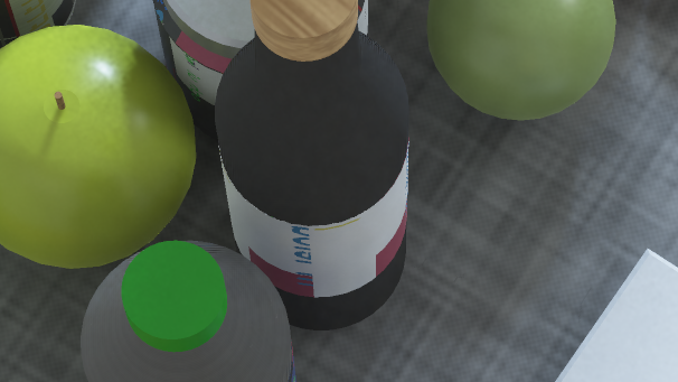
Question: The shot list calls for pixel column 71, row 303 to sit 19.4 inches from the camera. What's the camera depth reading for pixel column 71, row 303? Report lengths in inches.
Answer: 38.1

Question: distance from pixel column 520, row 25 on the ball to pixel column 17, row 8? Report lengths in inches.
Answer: 6.9

